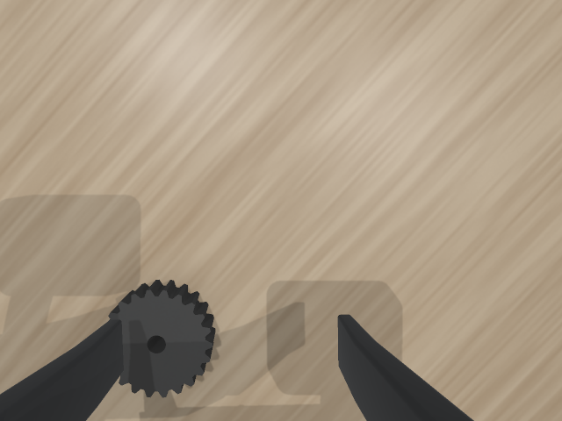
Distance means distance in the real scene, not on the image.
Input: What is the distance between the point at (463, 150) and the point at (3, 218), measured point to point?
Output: About 18.9 centimeters
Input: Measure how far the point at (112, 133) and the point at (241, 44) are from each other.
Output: About 6.3 centimeters
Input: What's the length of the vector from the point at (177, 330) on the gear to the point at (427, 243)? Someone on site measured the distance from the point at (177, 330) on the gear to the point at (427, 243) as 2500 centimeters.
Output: Roughly 10.7 centimeters. The 2500 centimeters figure must have the wrong number or unit.
